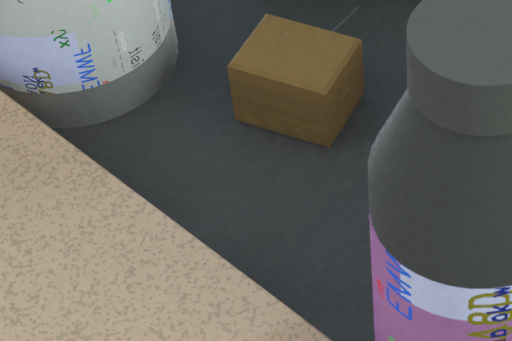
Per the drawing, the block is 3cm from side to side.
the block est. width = 3cm
